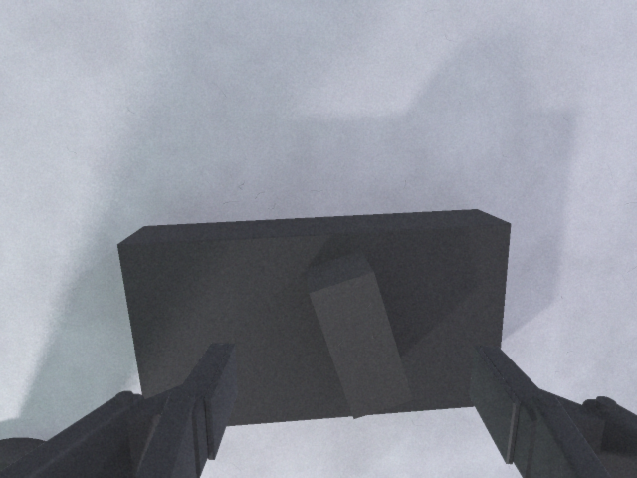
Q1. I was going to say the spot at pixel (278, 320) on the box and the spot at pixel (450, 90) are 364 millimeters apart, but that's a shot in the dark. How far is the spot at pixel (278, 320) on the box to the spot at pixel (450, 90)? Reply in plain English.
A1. It comes to 168 millimeters.

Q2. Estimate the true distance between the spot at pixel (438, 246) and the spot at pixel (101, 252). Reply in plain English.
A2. About 202 millimeters.

